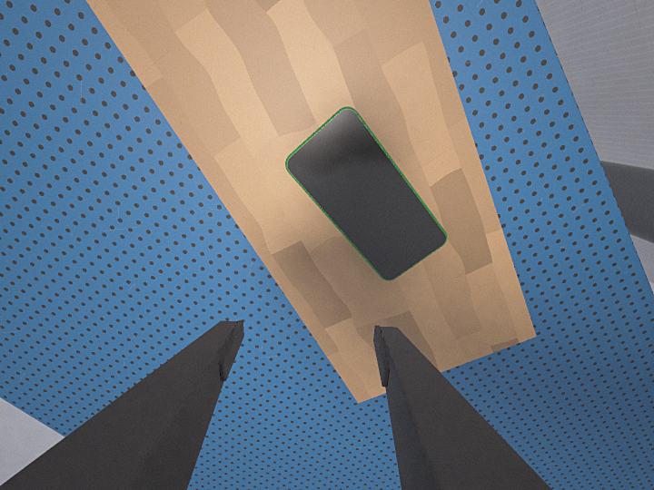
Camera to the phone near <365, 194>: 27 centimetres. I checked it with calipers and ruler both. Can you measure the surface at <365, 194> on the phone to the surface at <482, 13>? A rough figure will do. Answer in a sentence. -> It comes to 16 centimetres.
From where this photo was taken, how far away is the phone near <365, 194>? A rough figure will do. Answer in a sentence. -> You said it's 27 centimetres.
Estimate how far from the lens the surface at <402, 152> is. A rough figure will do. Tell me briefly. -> 26 centimetres.
